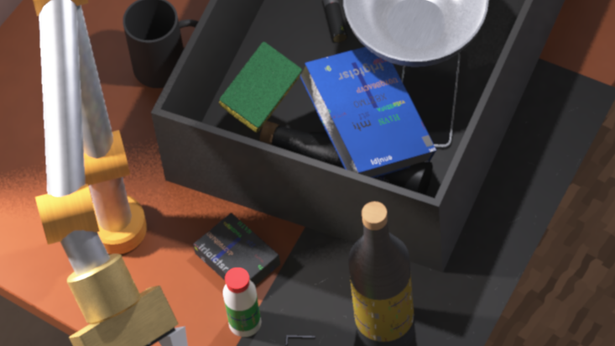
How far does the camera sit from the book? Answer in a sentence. The book is at a depth of 12.6 feet.
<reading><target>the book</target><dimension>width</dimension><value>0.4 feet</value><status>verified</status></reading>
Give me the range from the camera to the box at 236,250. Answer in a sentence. Measured from the camera, the box at 236,250 is 12.5 feet away.
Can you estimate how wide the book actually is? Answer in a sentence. The book measures 0.4 feet across.
